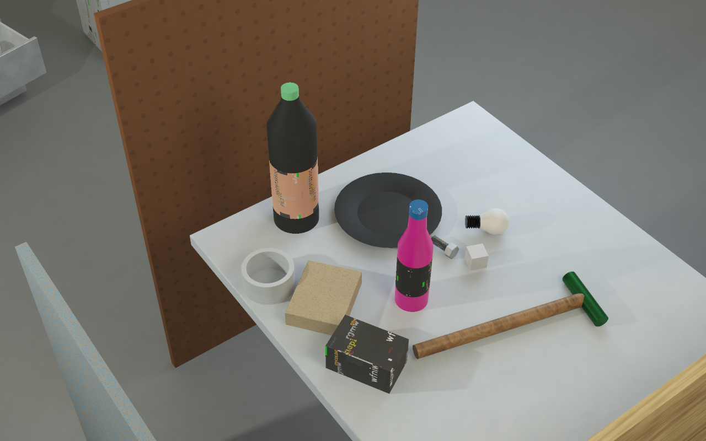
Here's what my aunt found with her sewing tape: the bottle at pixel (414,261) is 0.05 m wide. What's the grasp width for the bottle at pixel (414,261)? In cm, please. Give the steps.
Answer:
Actual size = 5.0 cm (from the question)
No estimate is needed, so the answer is 5.0 cm.
